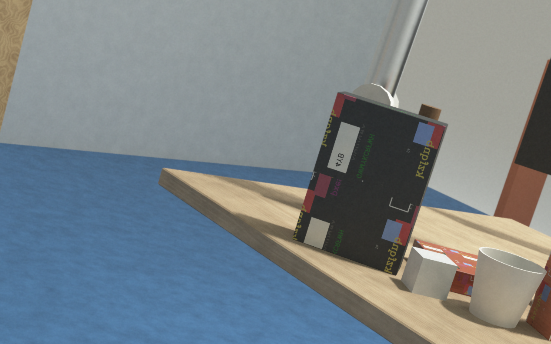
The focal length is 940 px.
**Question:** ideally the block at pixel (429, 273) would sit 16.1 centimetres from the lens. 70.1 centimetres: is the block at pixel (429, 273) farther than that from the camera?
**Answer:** Yes.

